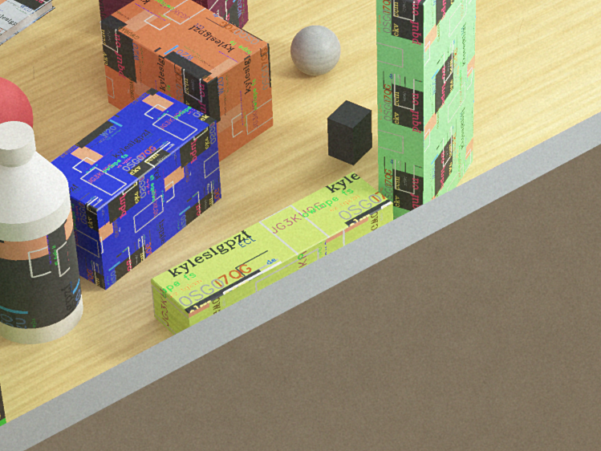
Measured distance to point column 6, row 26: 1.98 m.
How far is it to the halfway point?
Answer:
0.99 m.
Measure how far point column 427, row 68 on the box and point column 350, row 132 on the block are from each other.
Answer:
Approximately 0.15 m.
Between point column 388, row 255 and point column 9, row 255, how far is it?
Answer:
Approximately 0.51 m.
